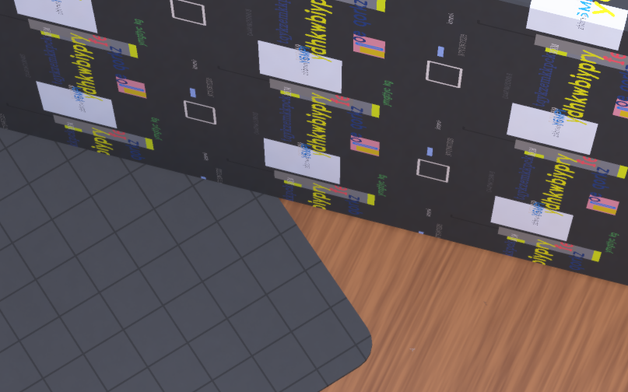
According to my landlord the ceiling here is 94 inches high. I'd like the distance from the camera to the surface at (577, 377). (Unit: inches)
About 33.1 inches.
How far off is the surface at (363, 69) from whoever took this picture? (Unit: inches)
About 29.1 inches.
